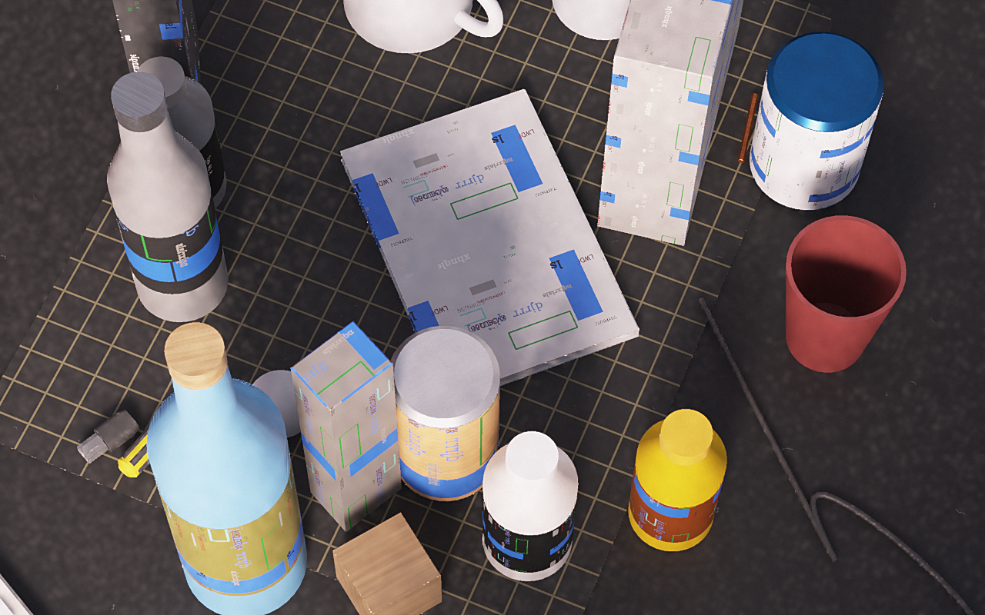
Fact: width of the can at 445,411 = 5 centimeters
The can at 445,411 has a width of 5 centimeters.
